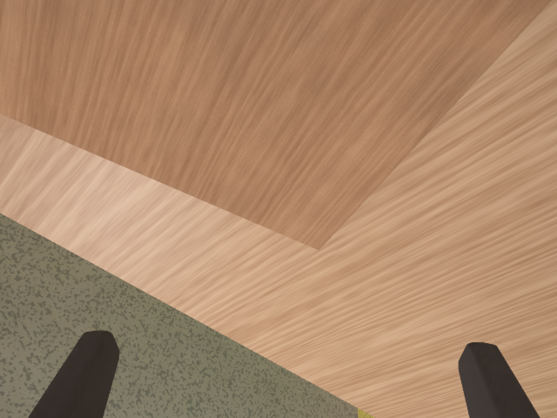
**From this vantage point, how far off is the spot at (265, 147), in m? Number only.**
0.188

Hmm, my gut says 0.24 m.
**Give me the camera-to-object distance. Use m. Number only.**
0.188

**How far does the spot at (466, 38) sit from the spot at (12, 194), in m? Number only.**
0.215

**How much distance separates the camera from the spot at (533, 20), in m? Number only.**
0.145

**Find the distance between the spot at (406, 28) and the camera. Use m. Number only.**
0.15

